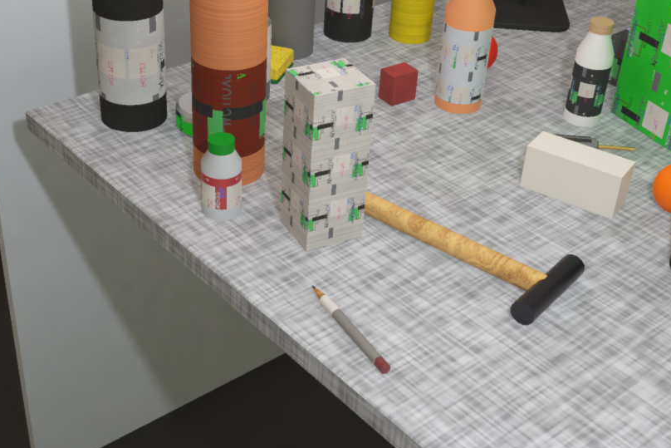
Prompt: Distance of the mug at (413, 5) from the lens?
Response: around 1559 mm

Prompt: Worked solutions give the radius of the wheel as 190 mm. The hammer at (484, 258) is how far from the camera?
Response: around 1101 mm

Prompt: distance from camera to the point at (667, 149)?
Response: around 1362 mm

